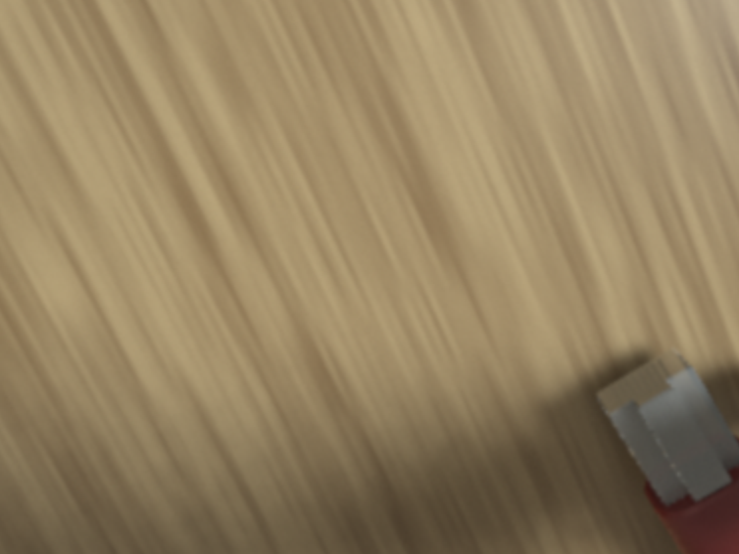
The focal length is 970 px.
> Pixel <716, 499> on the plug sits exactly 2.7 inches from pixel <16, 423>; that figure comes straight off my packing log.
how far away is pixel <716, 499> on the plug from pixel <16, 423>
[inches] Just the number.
2.7
